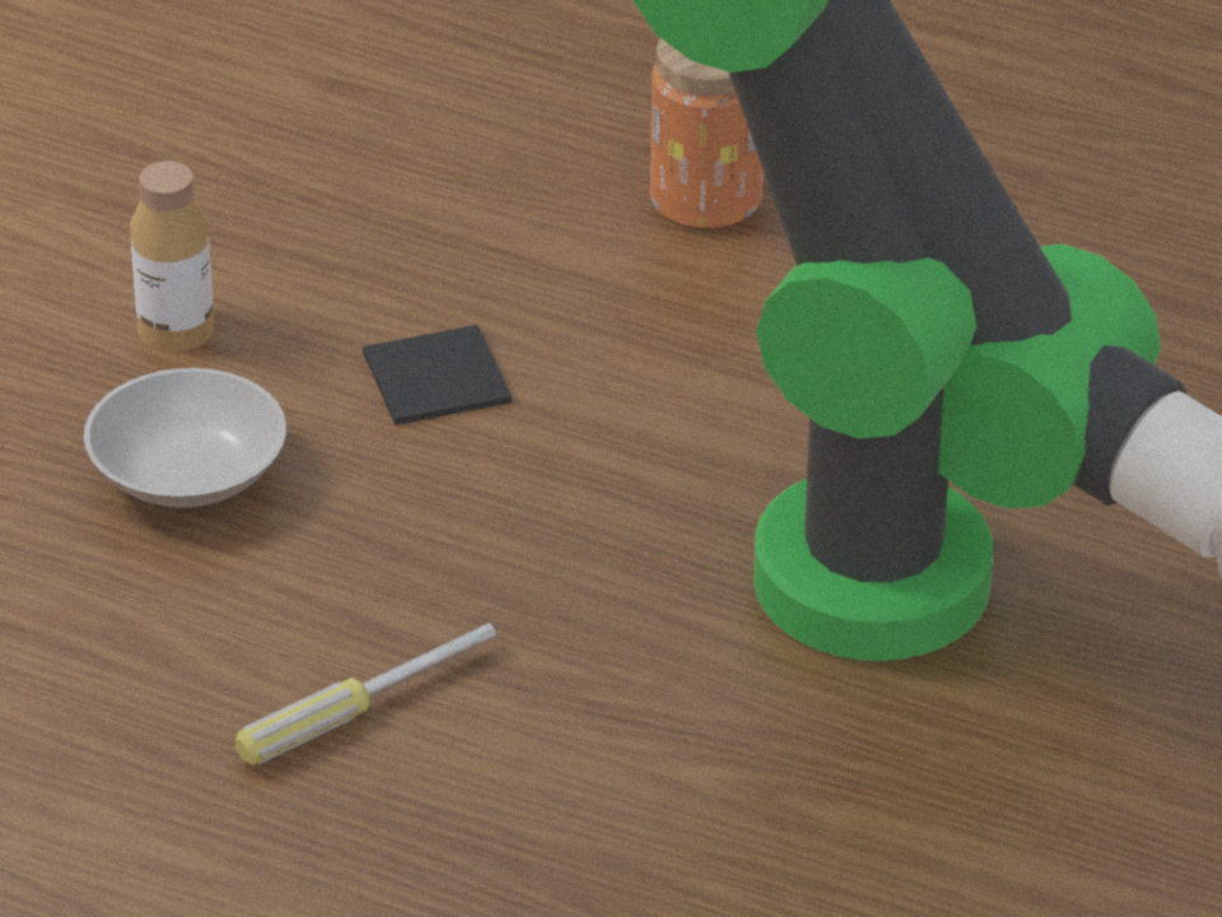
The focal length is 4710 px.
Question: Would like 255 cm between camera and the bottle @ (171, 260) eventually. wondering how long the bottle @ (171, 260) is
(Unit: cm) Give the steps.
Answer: Depth: about 266.5 cm
Opposite edges: (164, 161), (177, 351)
Apparent size = sqrt((177 - 164)^2 + (351 - 161)^2) = 190 px
Physical size = depth * apparent size / focal length = 266.5 * 190 / 4710 = 10.8 cm
